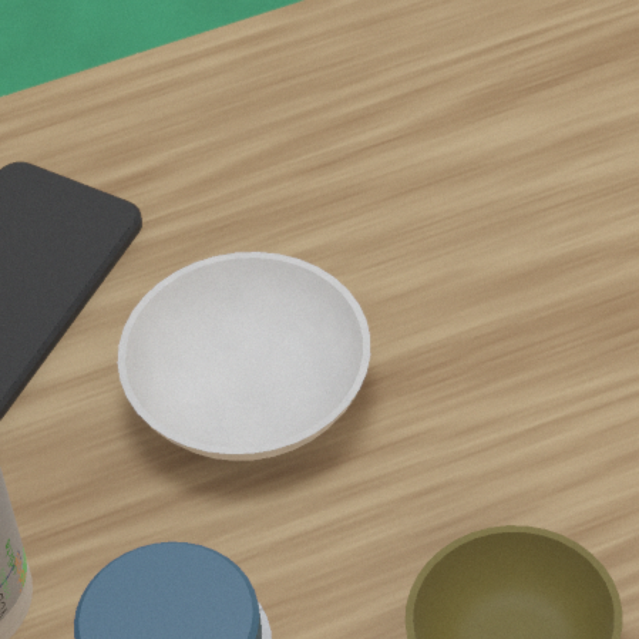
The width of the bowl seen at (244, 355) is 100 millimeters.
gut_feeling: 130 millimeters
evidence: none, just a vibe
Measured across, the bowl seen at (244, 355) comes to 100 millimeters.
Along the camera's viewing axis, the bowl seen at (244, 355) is 1069 millimeters out.
